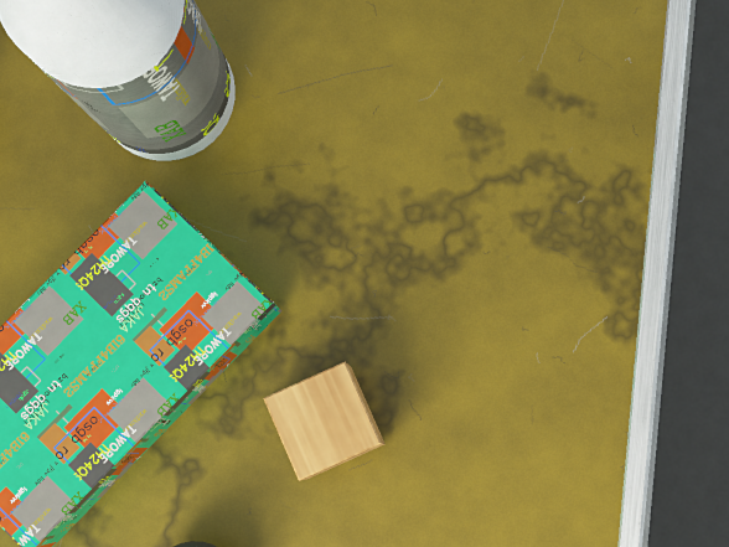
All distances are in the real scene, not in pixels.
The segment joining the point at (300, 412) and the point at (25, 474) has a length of 0.13 meters.
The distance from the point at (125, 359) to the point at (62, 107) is 0.142 meters.
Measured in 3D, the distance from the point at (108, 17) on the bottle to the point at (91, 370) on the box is 0.184 meters.
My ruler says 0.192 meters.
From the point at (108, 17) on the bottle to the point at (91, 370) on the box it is 0.192 meters.
